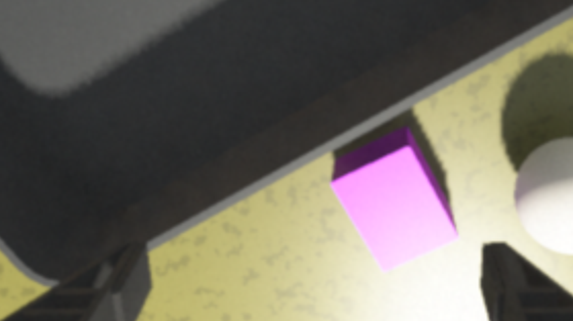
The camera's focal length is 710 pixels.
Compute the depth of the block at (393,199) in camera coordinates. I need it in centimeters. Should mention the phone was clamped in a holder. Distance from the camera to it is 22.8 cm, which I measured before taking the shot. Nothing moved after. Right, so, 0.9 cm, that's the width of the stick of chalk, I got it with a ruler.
No need to estimate: it's 22.8 cm.
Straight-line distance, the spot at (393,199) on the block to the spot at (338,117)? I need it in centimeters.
It comes to 4.1 cm.
